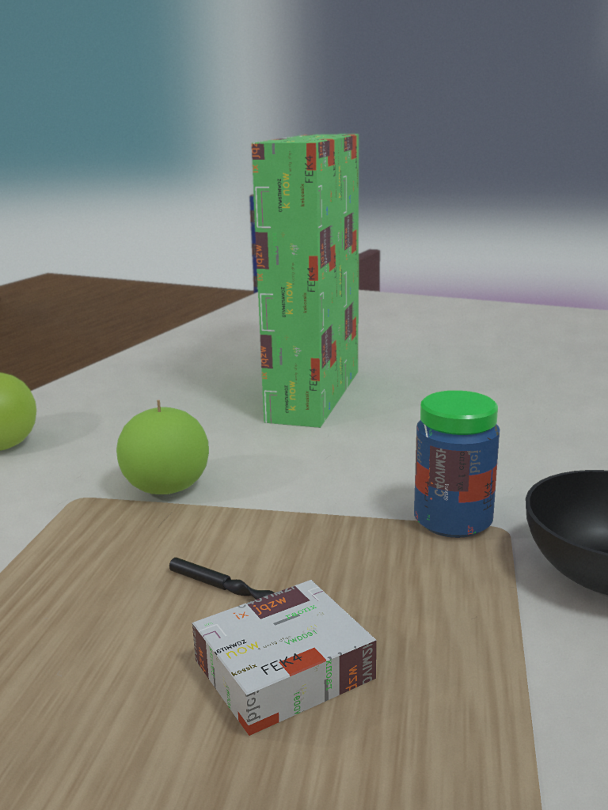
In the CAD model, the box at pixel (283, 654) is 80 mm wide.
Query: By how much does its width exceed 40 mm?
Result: 40 mm
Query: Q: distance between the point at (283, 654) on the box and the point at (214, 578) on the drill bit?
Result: approx. 108 mm
